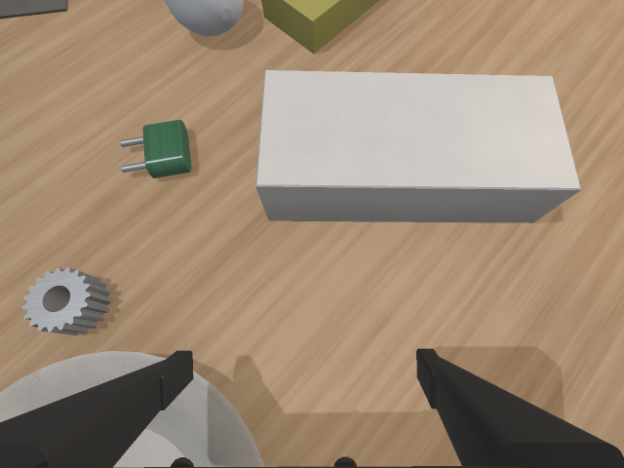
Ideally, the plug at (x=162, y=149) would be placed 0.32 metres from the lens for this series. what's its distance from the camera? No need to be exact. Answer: 0.24 metres.
